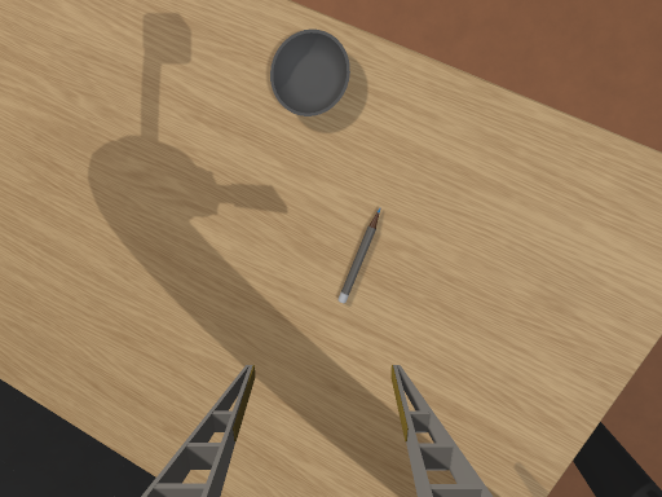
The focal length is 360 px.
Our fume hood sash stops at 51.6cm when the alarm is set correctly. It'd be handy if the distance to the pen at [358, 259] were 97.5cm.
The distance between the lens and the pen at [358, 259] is 36.3cm.
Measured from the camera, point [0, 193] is 45.2cm away.
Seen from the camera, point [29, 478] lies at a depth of 52.2cm.
